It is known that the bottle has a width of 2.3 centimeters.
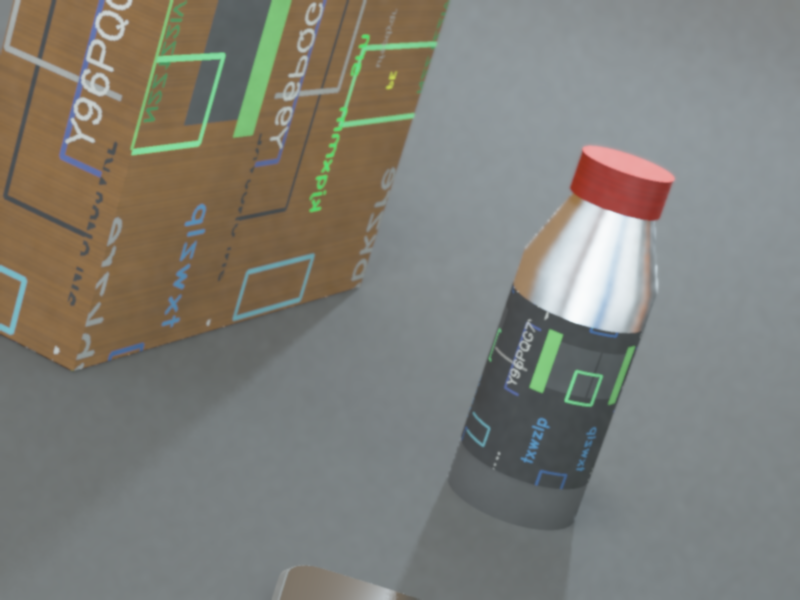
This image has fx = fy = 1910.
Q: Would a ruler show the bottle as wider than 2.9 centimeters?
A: No.
